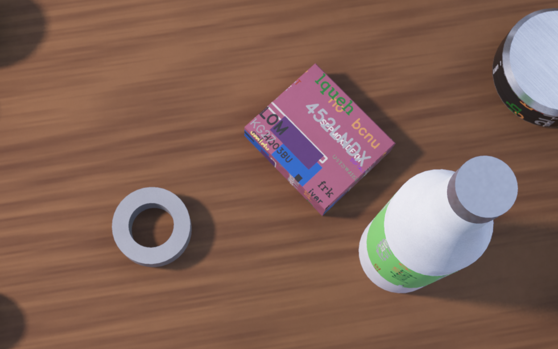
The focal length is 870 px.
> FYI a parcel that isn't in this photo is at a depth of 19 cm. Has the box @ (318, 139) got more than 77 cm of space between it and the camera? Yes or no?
No
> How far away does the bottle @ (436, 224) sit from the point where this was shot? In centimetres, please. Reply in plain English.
About 46 cm.
